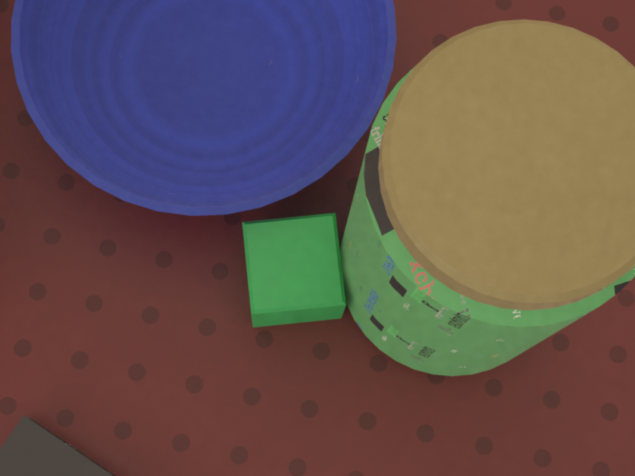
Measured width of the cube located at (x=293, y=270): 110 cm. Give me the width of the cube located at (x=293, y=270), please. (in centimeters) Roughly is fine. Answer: 110 cm can't be right. It looks like about 3 cm.
